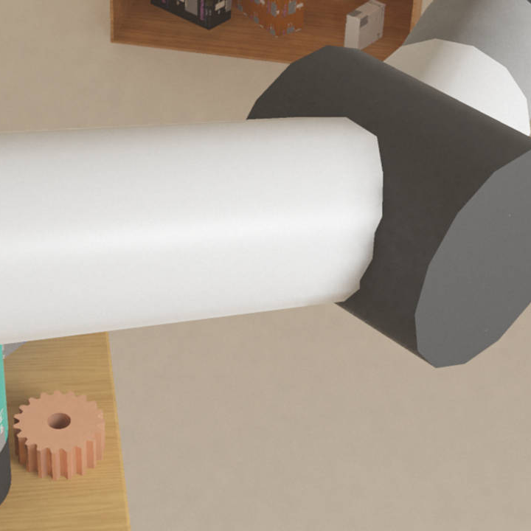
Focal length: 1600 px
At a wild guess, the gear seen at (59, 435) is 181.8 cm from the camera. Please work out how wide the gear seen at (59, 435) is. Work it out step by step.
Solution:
Depth ~ 95.4 cm
Edges: (14, 436), (104, 433)
Size in pixels = sqrt((104 - 14)**2 + (436 - 433)**2) = 90 px
Physical size = depth * size in pixels / focal length = 95.4 * 90 / 1600 = 5.4 cm
